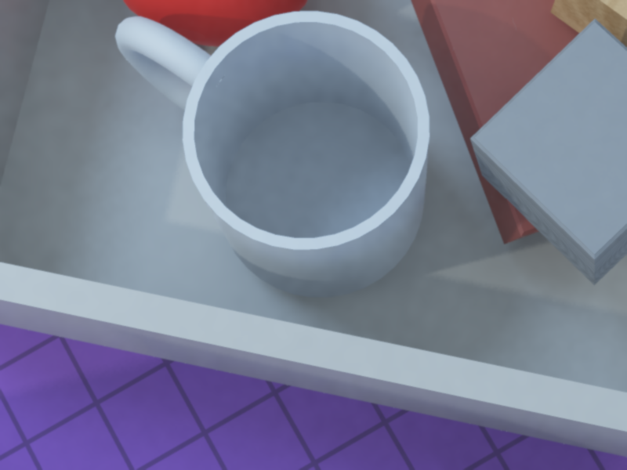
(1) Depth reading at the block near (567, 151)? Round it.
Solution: 15 in
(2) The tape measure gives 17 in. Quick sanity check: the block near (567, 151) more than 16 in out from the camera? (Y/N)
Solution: Y
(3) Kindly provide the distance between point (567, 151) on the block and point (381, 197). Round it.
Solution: 4 in
